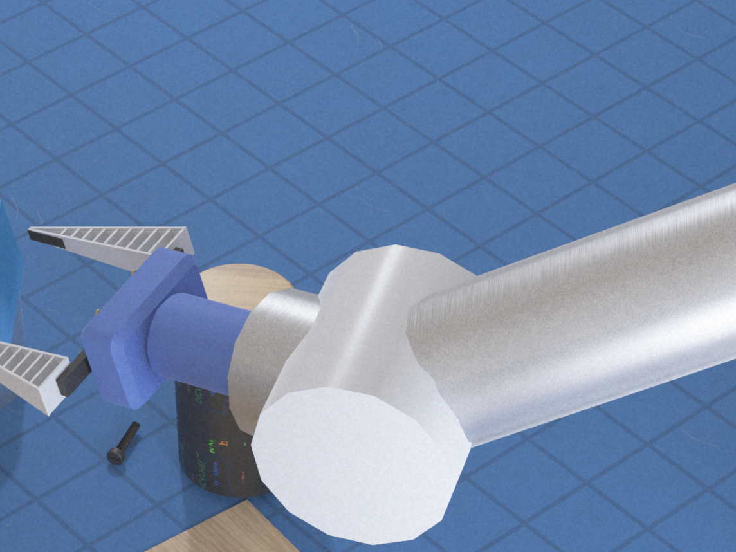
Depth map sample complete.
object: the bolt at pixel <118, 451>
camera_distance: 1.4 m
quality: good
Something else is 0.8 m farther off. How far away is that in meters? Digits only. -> 2.2
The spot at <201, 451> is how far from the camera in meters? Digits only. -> 1.37
